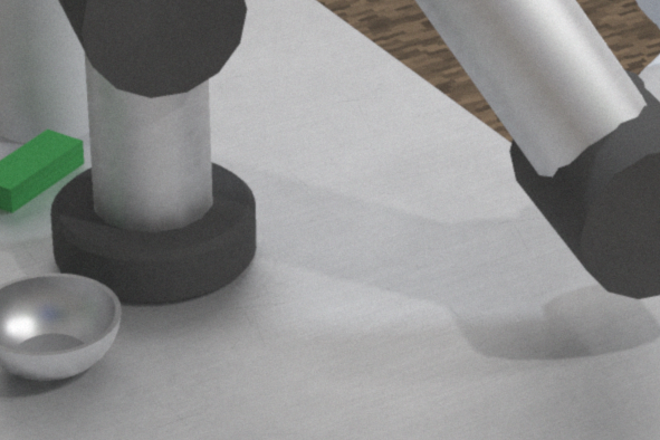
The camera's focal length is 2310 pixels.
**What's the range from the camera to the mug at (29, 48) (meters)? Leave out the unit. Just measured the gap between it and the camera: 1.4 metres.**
1.4

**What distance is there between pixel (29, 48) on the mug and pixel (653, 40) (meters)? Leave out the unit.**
1.69

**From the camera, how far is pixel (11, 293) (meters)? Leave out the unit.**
1.24

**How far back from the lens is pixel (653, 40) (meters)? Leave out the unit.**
2.98

